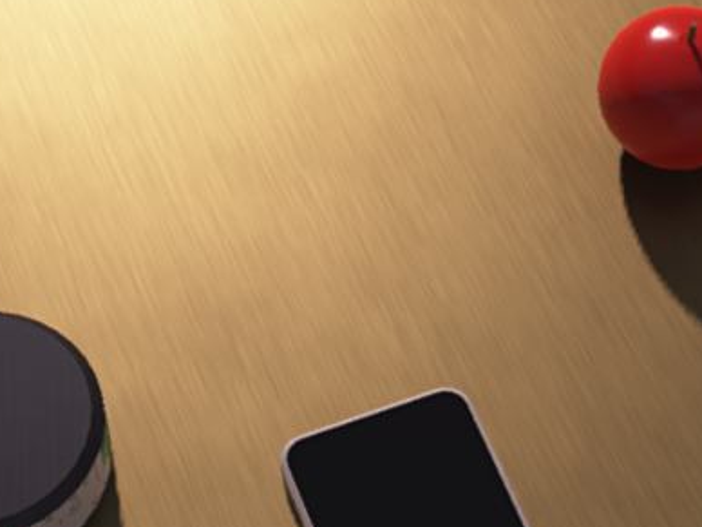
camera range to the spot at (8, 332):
74 centimetres
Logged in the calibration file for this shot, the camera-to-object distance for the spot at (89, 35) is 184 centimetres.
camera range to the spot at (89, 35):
184 centimetres
